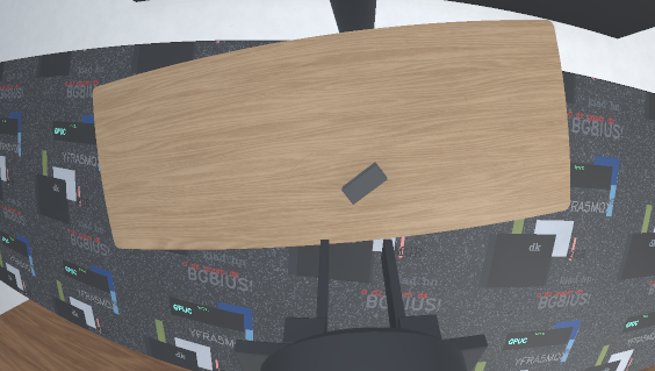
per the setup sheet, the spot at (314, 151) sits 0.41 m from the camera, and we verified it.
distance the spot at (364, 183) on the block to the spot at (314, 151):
0.07 m
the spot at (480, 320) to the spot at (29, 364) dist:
0.97 m
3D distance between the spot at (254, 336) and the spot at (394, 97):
0.39 m
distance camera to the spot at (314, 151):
0.41 m
